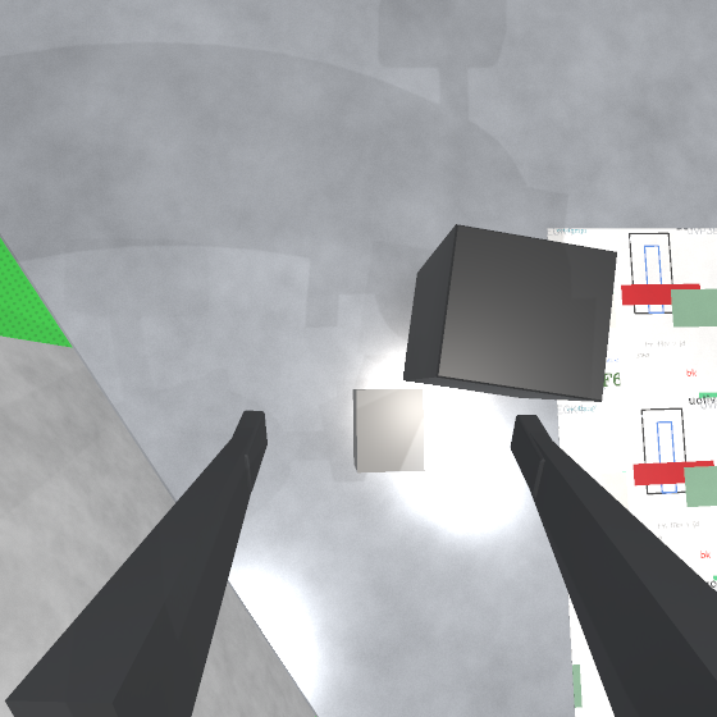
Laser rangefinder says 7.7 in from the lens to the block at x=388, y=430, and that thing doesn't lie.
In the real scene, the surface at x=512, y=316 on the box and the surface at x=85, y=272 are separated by 7.6 in, point to point.
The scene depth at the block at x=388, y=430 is 7.7 in.
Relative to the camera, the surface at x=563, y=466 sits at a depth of 4.4 in.
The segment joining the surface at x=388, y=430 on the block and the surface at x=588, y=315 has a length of 3.5 in.
